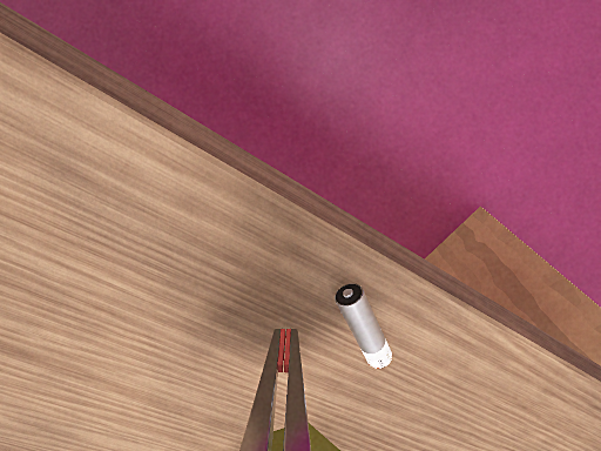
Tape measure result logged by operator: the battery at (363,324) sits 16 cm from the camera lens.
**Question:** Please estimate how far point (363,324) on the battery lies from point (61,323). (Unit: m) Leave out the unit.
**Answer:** 0.183

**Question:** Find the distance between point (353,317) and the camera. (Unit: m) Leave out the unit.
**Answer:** 0.157

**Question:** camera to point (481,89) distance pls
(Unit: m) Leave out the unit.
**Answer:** 0.81

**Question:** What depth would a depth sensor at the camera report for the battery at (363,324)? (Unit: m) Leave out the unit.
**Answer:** 0.16

